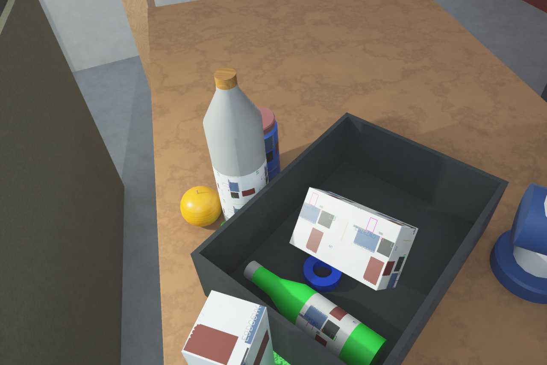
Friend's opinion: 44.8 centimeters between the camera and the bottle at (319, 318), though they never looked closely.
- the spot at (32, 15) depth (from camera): 129.3 centimeters
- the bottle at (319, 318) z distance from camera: 60.6 centimeters
